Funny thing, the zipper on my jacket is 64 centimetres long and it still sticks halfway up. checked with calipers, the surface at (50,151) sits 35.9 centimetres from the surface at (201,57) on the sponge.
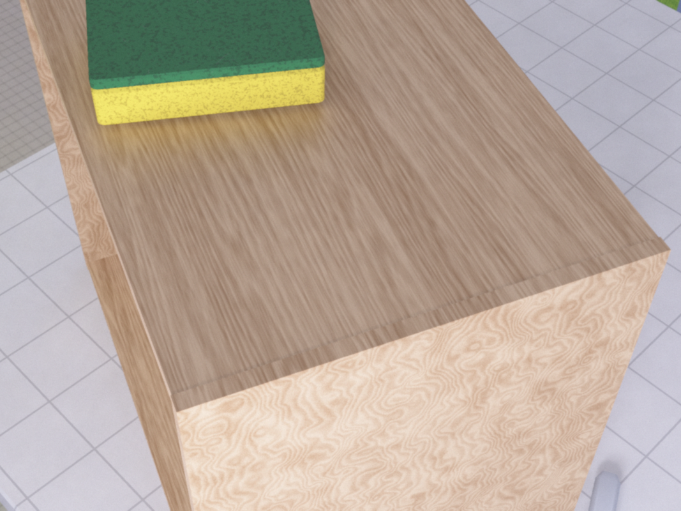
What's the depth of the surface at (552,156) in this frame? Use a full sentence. The distance between the lens and the surface at (552,156) is 42.5 centimetres.
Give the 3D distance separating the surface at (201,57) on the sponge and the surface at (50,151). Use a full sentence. The Euclidean distance from the surface at (201,57) on the sponge to the surface at (50,151) measures 35.9 centimetres.
